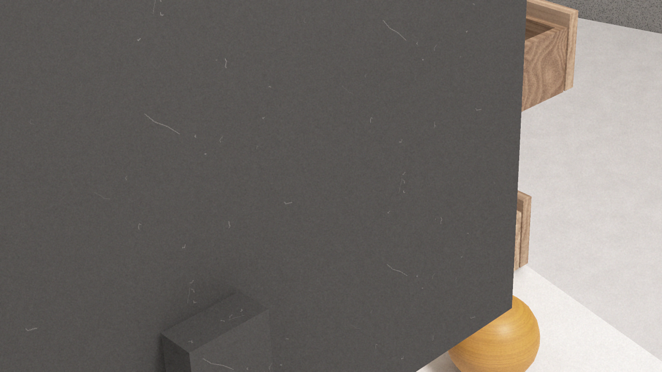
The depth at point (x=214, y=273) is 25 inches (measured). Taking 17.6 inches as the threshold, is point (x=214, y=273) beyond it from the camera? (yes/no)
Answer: Yes.
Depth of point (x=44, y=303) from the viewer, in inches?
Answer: 22 inches.
